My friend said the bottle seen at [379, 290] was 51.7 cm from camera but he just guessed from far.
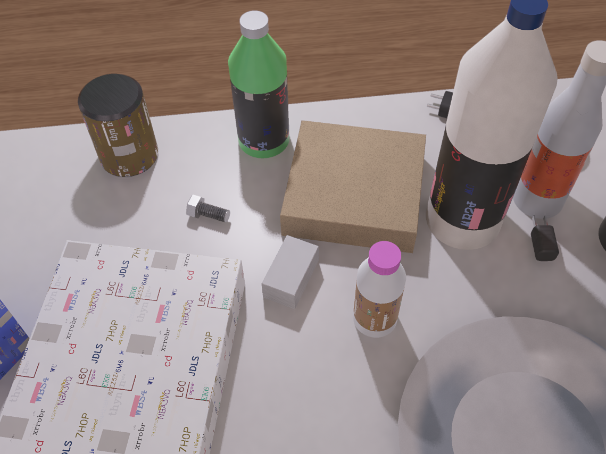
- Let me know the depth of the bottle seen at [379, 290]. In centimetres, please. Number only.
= 68.8
